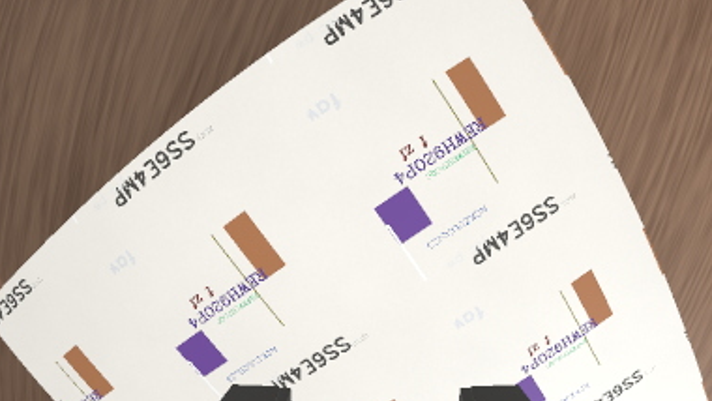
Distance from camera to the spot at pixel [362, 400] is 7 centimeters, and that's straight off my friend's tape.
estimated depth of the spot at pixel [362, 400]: 7 centimeters
